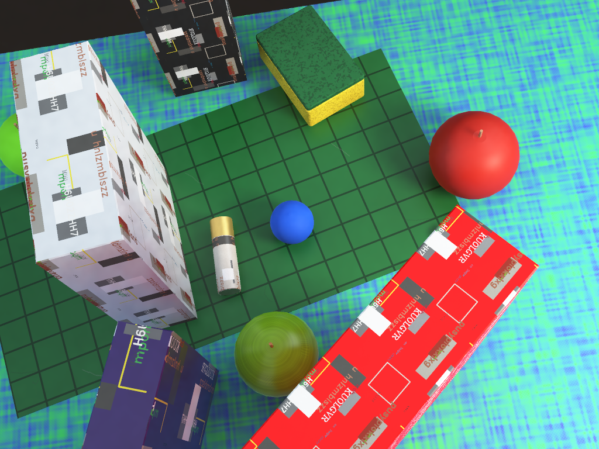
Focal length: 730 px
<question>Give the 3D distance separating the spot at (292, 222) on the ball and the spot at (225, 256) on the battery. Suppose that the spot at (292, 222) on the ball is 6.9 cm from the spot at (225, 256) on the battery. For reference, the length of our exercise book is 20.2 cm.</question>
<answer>6.9 cm</answer>
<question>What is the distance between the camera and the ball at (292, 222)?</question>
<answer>65.1 cm</answer>
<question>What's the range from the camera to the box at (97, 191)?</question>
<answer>47.4 cm</answer>
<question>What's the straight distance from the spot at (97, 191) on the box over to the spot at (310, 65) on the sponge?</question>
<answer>30.2 cm</answer>
